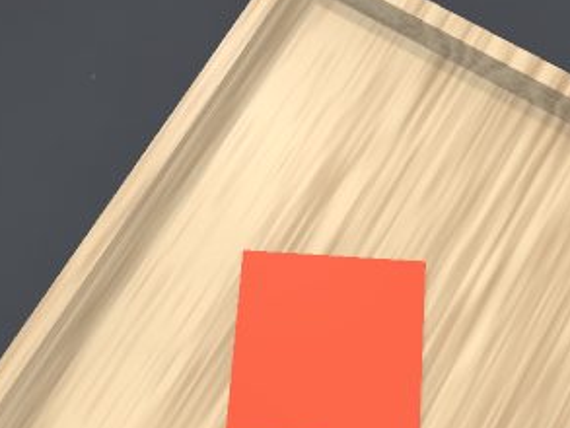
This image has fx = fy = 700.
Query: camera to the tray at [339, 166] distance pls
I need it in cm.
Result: 21.8
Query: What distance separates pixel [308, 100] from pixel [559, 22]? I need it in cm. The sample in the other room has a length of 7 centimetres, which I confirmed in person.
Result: 8.8
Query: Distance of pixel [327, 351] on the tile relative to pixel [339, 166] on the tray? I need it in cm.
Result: 5.8
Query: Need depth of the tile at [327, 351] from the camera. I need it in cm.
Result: 19.7
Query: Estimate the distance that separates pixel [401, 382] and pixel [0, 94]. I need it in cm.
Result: 15.7
